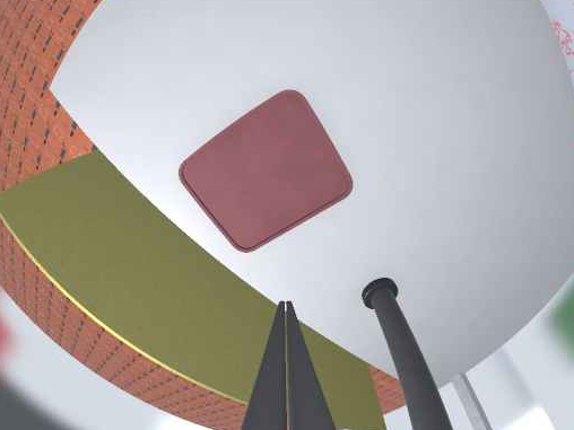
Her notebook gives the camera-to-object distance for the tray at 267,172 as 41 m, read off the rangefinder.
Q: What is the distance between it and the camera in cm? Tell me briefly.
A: 41 m can't be right. It looks like about 40.7cm.
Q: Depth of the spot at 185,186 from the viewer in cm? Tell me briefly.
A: I'd estimate 40.4cm.
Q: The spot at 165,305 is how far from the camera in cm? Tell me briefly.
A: 62.7cm or so.
